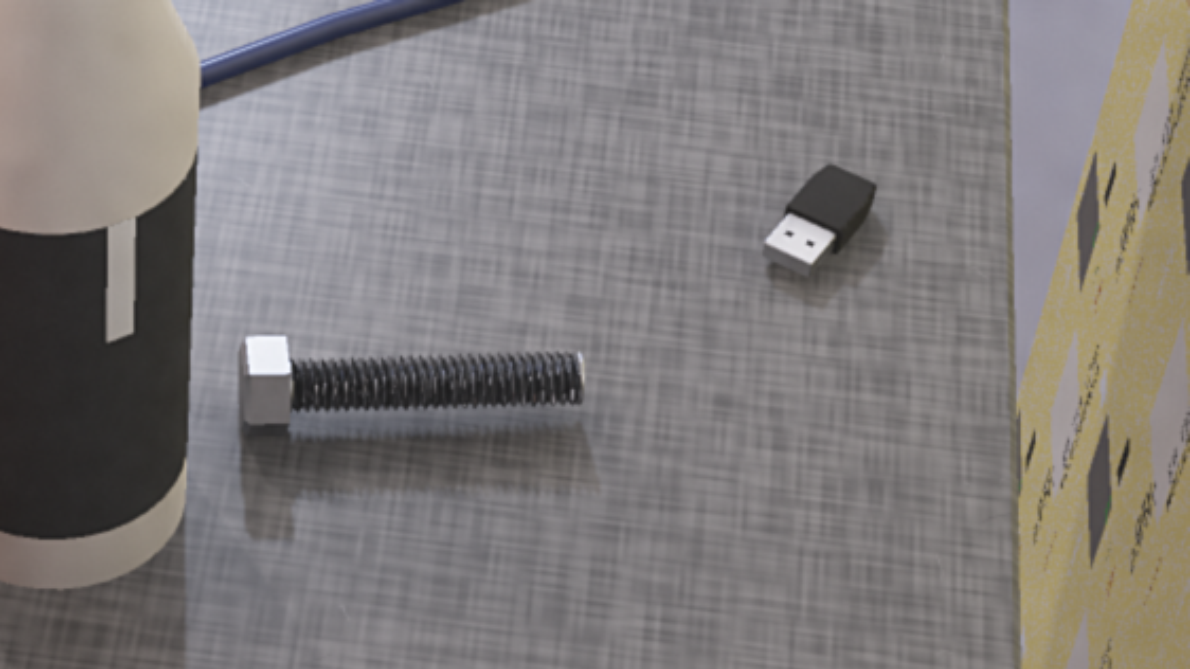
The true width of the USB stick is 1.6 cm.
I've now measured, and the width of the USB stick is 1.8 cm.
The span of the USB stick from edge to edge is 1.8 cm.
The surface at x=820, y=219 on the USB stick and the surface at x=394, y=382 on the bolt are 13.1 cm apart.
